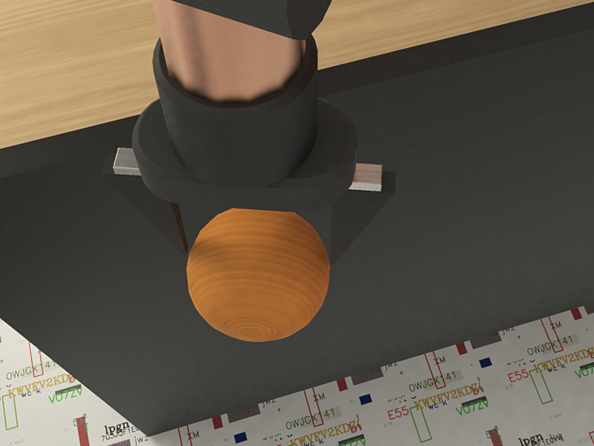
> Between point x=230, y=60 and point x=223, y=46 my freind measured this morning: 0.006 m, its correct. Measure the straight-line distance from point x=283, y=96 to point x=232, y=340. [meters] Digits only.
0.537
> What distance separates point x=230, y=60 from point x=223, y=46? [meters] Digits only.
0.006
